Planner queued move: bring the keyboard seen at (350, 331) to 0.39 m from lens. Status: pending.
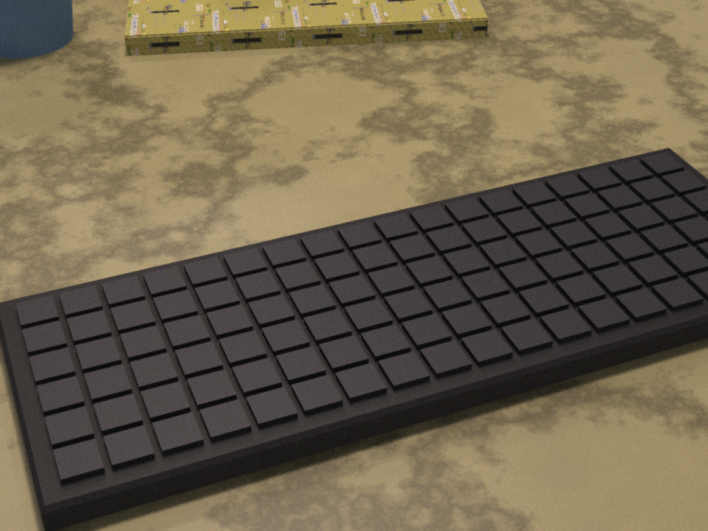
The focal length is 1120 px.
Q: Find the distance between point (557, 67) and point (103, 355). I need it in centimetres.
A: Roughly 37.5 centimetres
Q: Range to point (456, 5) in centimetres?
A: Roughly 75.2 centimetres
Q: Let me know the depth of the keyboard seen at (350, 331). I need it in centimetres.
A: Roughly 47.6 centimetres
